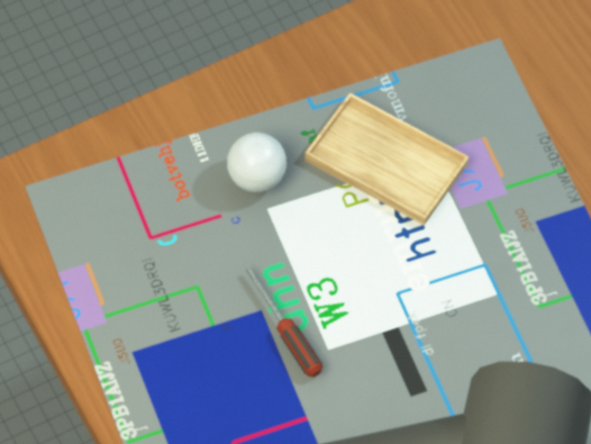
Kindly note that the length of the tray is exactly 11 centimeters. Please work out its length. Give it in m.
According to the information above, 0.11 m.
